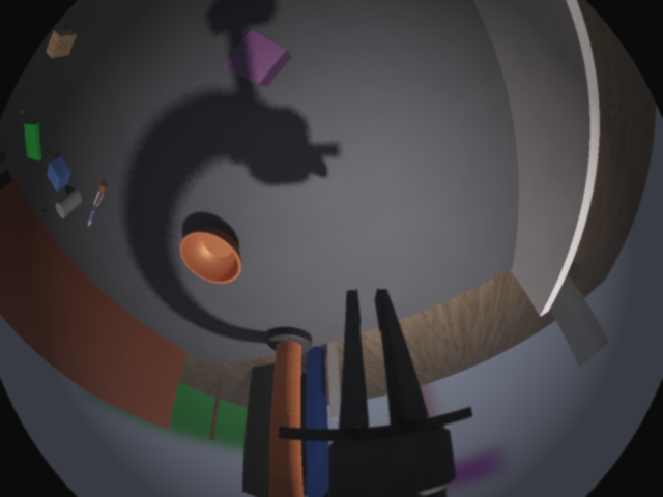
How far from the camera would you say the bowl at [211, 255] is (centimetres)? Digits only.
26.4
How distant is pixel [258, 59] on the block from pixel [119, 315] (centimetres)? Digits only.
86.5
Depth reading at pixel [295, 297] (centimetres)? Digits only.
33.1
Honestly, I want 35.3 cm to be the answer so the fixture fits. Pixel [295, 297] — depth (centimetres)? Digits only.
33.1
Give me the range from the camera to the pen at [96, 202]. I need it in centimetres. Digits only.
18.5
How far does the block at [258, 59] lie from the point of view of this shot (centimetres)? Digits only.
11.1
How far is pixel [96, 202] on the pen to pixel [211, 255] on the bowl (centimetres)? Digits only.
21.2
